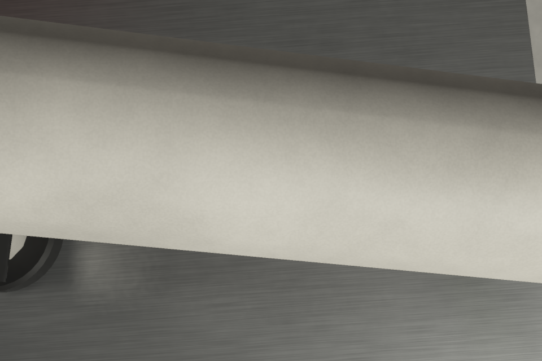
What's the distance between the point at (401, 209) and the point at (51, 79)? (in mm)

It comes to 106 millimetres.

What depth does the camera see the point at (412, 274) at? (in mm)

733 millimetres or so.

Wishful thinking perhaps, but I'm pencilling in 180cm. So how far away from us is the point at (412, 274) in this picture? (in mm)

About 733 millimetres from the camera.

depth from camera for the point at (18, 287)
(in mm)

I'd estimate 717 millimetres.

